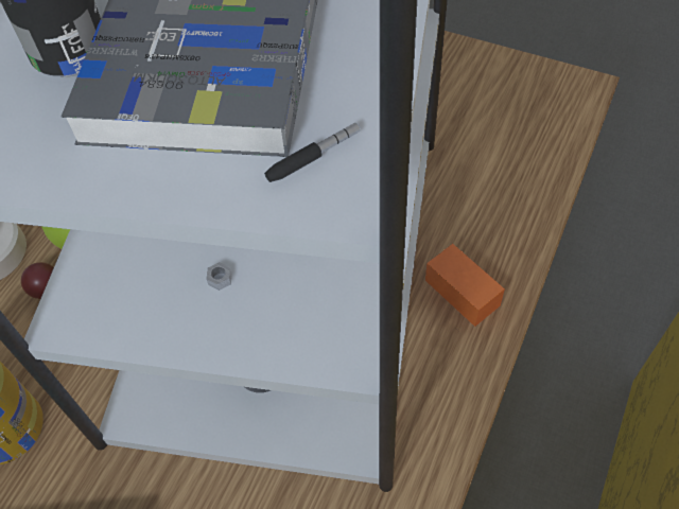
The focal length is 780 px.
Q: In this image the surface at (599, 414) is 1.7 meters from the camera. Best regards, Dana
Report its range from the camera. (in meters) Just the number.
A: 1.7
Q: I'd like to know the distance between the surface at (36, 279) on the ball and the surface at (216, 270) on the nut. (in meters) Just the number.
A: 0.336
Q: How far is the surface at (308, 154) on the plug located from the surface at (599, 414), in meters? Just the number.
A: 1.429
